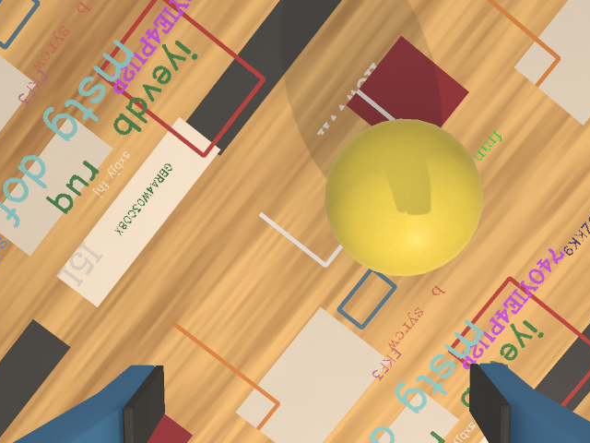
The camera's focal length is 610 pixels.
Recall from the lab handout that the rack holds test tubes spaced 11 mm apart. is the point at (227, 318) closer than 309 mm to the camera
yes
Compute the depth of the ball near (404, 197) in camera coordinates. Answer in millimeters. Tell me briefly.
Seen from the camera, the ball near (404, 197) lies at a depth of 193 mm.
